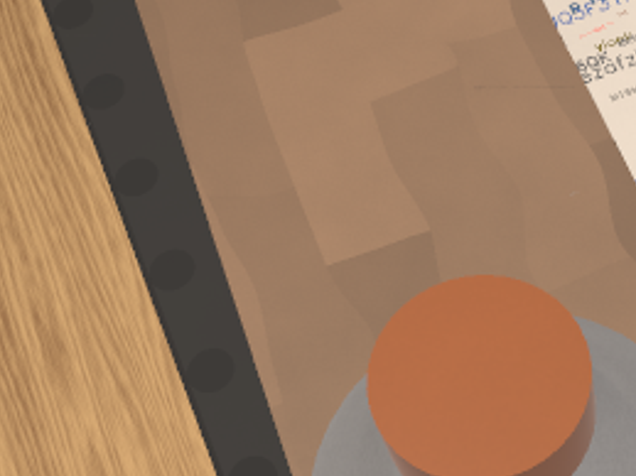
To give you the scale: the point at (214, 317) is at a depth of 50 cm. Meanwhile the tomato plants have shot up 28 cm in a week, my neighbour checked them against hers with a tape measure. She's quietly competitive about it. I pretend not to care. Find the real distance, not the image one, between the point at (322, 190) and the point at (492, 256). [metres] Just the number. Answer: 0.07
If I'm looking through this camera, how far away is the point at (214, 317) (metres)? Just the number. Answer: 0.5
